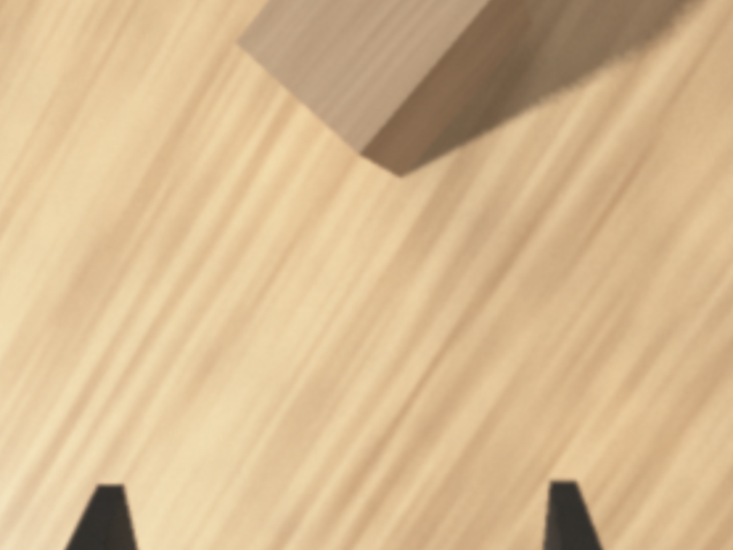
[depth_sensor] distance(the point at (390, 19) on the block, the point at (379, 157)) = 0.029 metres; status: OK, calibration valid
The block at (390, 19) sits 0.207 metres from the camera.
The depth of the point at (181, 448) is 0.261 metres.
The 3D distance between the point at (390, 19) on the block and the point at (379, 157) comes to 0.029 metres.
